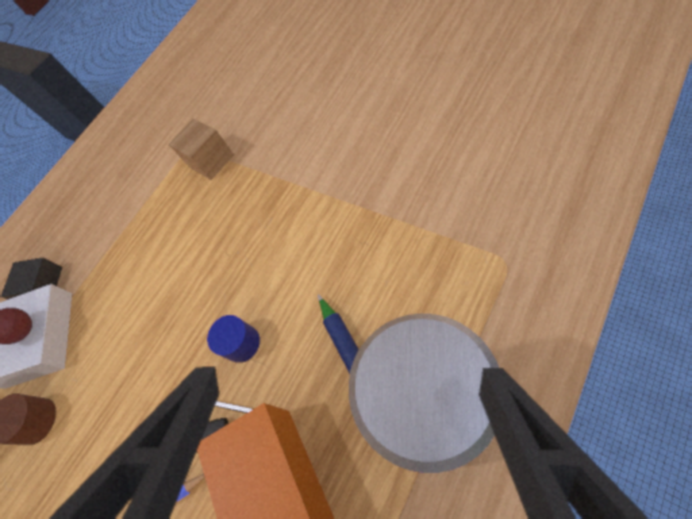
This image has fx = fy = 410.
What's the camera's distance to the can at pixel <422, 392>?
That's 17.2 cm.
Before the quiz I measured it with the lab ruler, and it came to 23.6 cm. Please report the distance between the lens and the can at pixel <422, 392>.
Based on your figure, 23.6 cm.
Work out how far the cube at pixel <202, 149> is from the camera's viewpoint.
55.1 cm from the camera.
